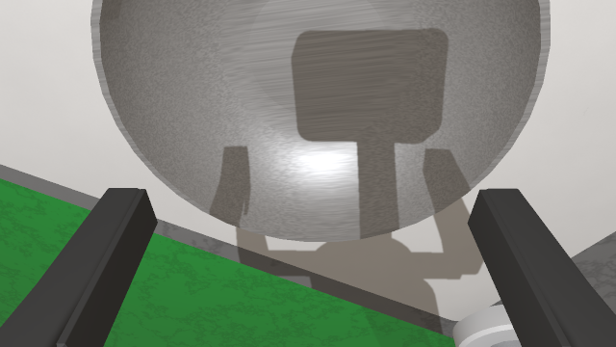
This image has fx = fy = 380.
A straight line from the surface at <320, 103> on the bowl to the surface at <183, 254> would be 132.7 cm long.
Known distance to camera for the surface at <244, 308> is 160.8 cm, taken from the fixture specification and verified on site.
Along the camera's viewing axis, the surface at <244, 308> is 160.8 cm out.
